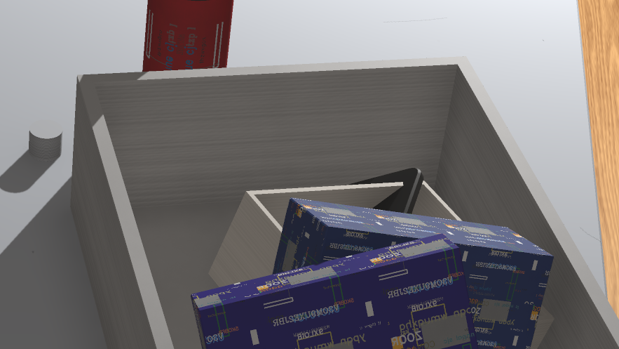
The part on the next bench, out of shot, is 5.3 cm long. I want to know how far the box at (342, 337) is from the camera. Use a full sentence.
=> The z-distance from the camera to the box at (342, 337) is 115.3 cm.
